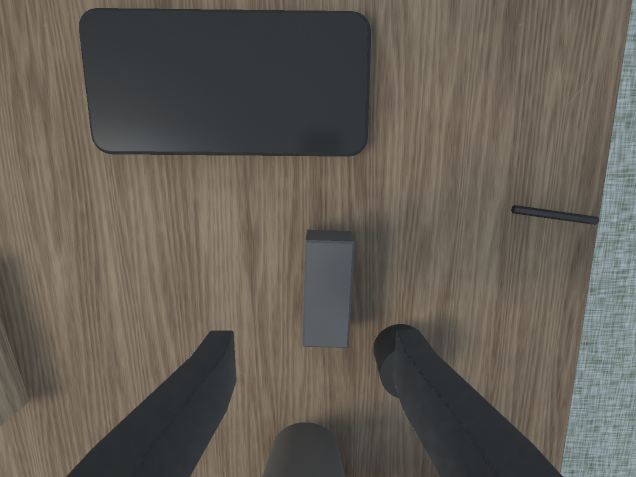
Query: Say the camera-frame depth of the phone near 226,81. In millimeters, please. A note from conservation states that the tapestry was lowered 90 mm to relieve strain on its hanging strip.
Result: 224
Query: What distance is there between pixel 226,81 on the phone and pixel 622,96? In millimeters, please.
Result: 1293
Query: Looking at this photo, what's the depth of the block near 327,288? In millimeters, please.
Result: 224
